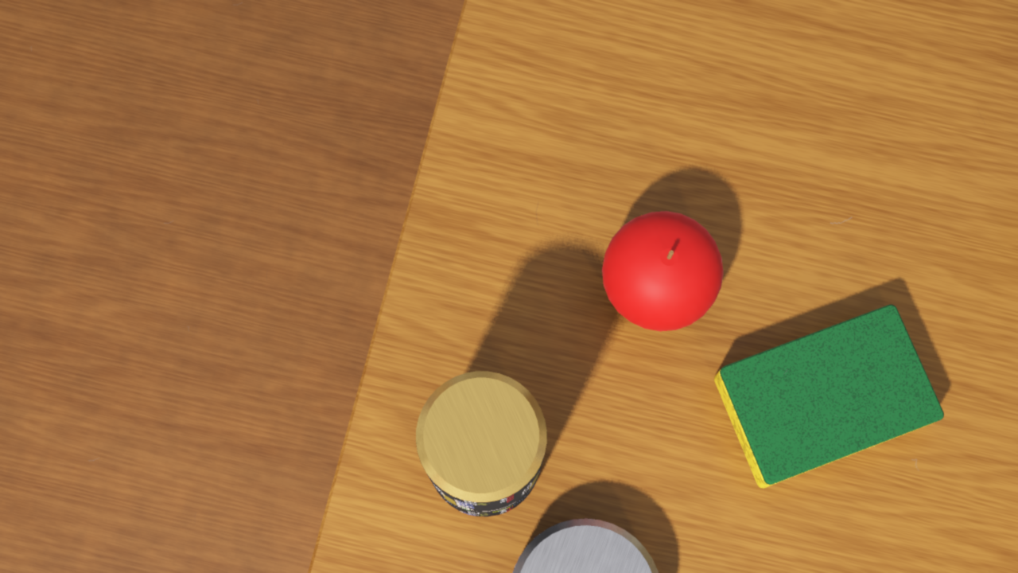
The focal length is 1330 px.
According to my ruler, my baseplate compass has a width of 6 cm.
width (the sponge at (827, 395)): 7.1 cm
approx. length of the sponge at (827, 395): 11.4 cm
